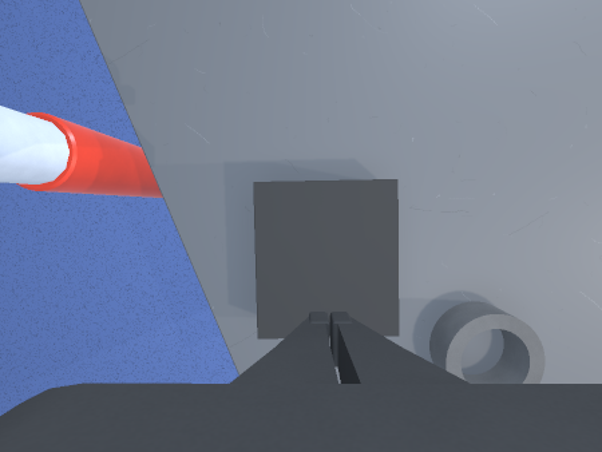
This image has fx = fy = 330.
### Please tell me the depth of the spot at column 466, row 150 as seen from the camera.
Around 15.7 in

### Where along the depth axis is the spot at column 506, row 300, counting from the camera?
Around 16.1 in

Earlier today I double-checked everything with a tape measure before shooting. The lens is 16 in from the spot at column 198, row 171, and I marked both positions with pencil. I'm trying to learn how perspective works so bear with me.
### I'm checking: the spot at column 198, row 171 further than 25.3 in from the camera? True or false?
False

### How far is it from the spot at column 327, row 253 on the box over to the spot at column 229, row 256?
Around 5.3 in

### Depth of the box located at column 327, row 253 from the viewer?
Around 13.5 in

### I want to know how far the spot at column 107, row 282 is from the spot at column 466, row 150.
Around 51.2 in

